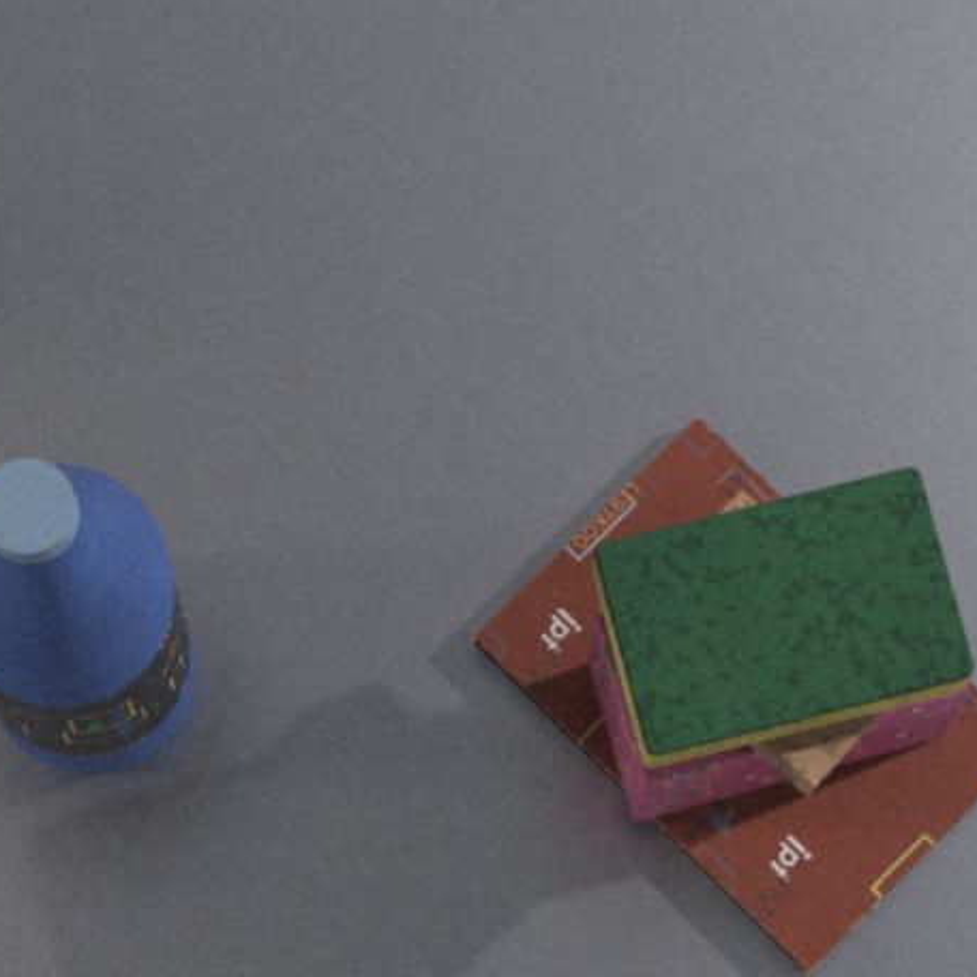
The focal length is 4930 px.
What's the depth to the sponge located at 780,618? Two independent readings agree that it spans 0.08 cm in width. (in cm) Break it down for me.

0.08 cm can't be right, so I'll go by the picture.
Physical size ≈ 7.6 cm
Edges: (755, 506), (810, 727)
Apparent size = sqrt((810 - 755)^2 + (727 - 506)^2) = 228 px
Depth = focal length * physical size / apparent size = 4930 * 7.6 / 228 = 164.3 cm
